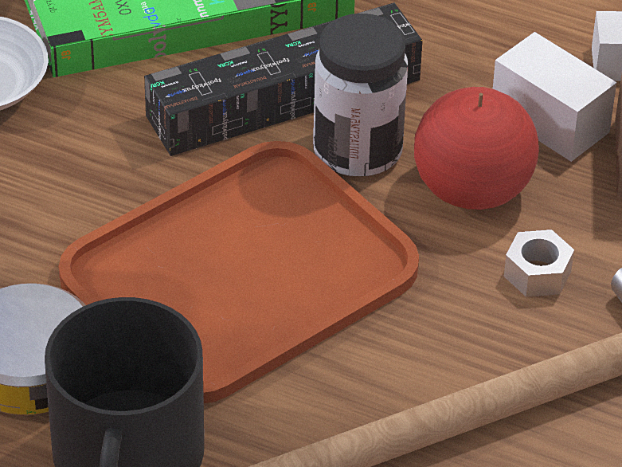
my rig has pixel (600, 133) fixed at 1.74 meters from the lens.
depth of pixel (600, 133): 1.74 meters.
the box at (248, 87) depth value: 1.72 meters.
